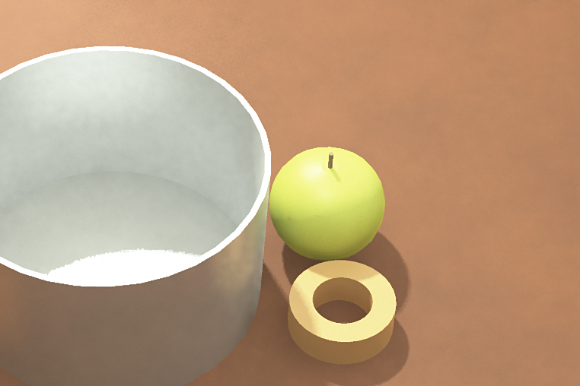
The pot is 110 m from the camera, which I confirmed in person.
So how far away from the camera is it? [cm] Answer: I think there's been a mix-up: it looks like 105.3 cm, not 110 m.
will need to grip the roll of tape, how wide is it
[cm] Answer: about 5.6 cm
